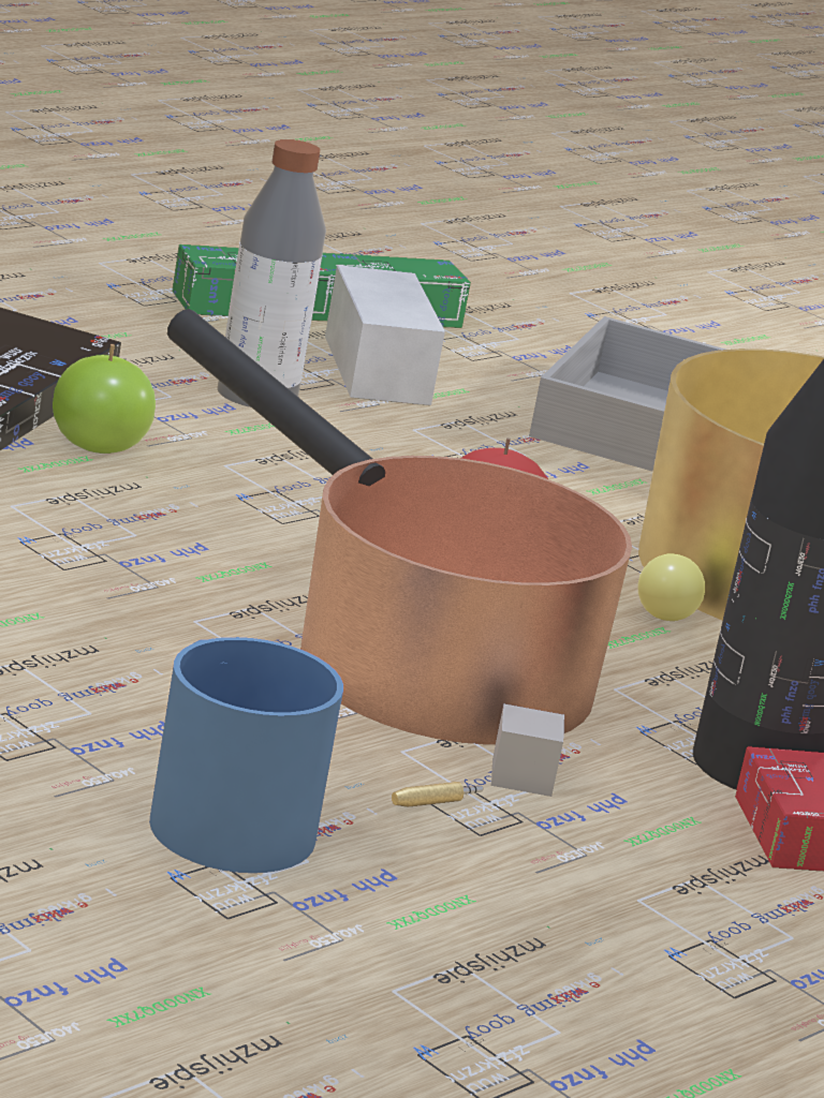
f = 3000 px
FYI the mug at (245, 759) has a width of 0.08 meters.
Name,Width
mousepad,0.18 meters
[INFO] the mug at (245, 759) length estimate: 0.12 meters.
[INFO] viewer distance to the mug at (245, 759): 1.4 meters.
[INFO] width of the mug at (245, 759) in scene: 0.08 meters.
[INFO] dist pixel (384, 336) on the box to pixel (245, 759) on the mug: 0.68 meters.
